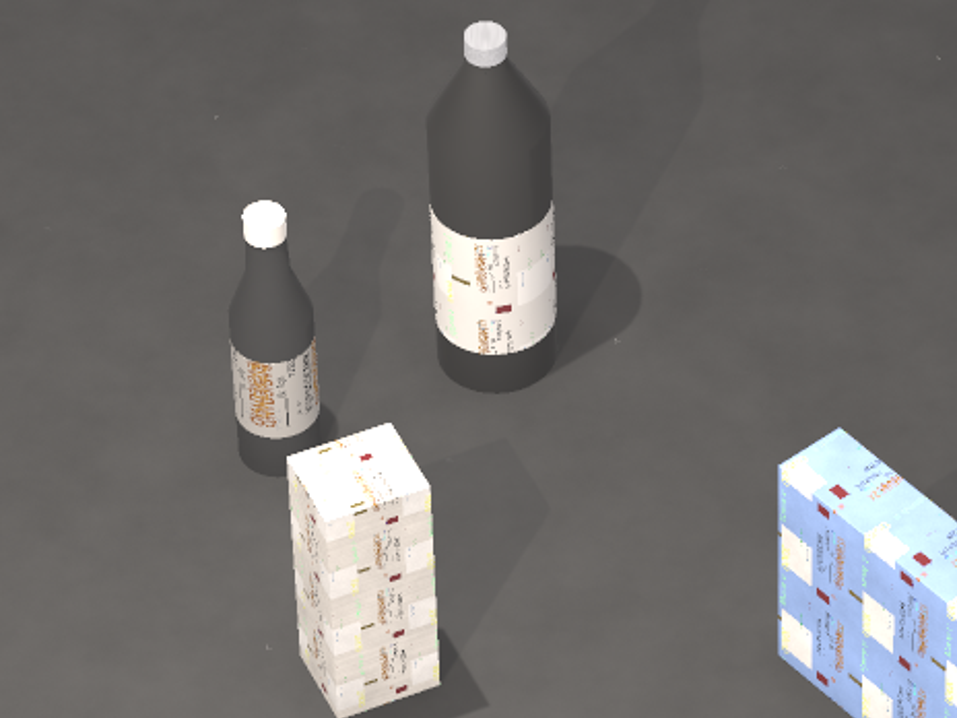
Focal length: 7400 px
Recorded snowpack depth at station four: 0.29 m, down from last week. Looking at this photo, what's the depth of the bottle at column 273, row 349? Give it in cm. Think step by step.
Actual span ≈ 5.8 cm
Opposite edges: (232, 341), (314, 335)
Apparent span = √((314 - 232)² + (341 - 335)²) = 82 px
Depth = focal length × actual span / apparent span = 7400 × 5.8 / 82 = 523.4 cm
